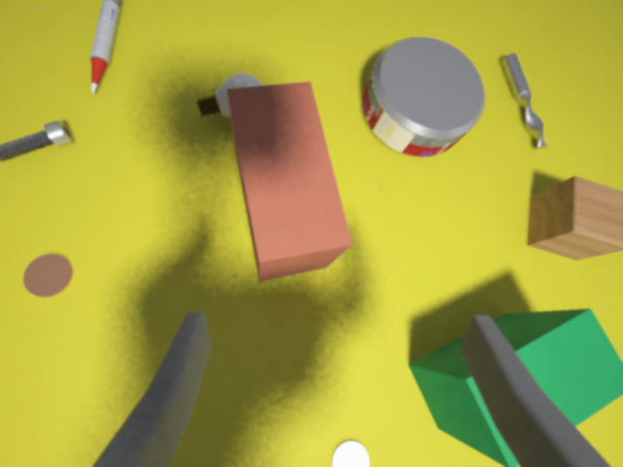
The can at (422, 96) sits 0.235 m from the camera.
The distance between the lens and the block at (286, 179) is 0.168 m.
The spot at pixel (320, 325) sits 0.218 m from the camera.
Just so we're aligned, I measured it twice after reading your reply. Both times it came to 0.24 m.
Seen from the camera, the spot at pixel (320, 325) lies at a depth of 0.24 m.
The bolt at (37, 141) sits 0.233 m from the camera.
